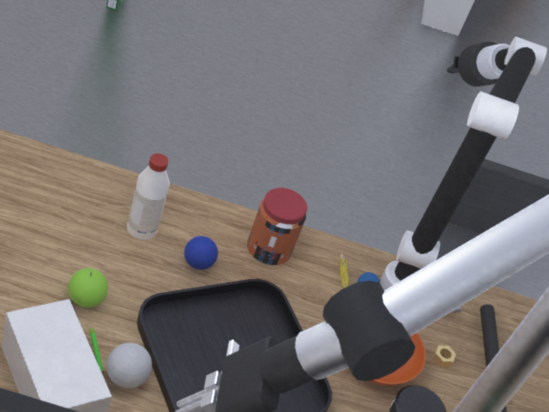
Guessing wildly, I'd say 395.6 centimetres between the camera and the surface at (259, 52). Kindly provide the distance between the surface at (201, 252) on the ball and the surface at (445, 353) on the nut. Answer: Roughly 44.3 centimetres.
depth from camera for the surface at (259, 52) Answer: Roughly 367.4 centimetres.
